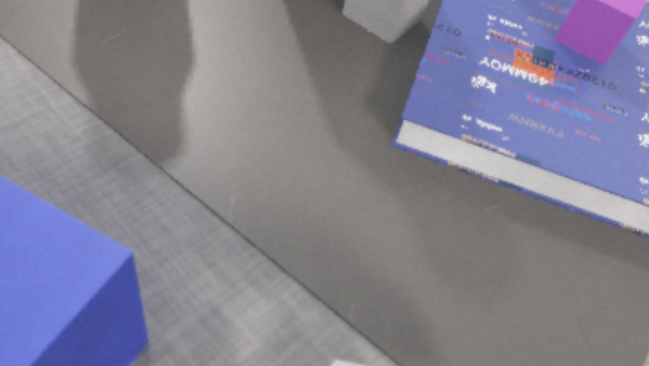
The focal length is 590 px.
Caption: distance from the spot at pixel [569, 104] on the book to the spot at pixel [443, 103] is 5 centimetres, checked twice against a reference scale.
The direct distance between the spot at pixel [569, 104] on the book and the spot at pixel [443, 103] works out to 5 centimetres.
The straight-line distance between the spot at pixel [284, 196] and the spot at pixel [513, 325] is 8 centimetres.
